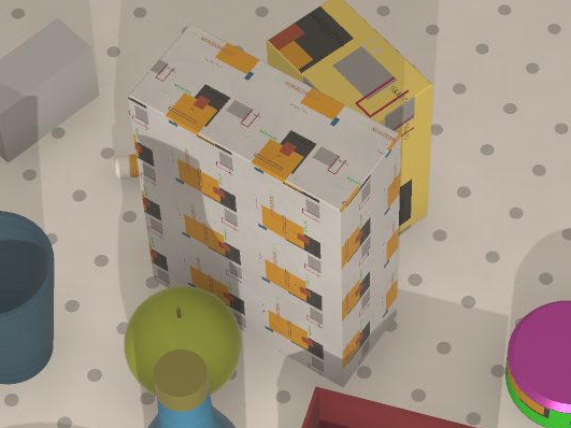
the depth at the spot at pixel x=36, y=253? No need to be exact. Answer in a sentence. In camera coordinates, the spot at pixel x=36, y=253 has a depth of 1.5 m.
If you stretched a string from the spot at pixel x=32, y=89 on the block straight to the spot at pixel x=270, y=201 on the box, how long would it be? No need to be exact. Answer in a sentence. The vector from the spot at pixel x=32, y=89 on the block to the spot at pixel x=270, y=201 on the box has a length of 0.3 m.
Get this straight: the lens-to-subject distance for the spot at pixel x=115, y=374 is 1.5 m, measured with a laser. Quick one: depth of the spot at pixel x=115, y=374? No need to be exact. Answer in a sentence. Measured from the camera, the spot at pixel x=115, y=374 is 1.5 m away.
